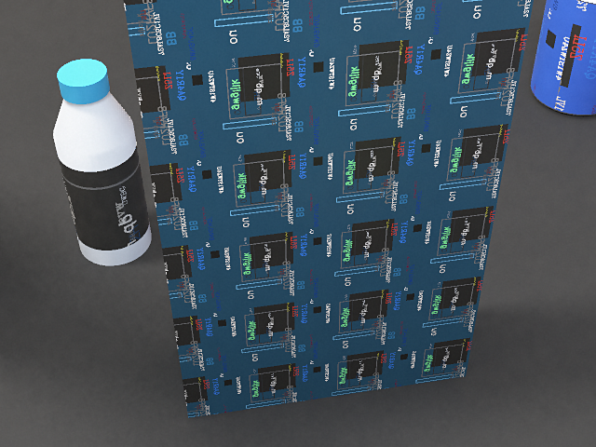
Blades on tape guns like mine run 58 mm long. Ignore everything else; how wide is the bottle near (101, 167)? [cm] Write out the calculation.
Distance ~ 60.3 cm
Endpoints: (62, 169), (137, 154)
Size in pixels = sqrt((137 - 62)**2 + (169 - 154)**2) = 76 px
Focal length ~ 930 px
True size = distance * size in pixels / focal length = 60.3 * 76 / 930 = 4.9 cm
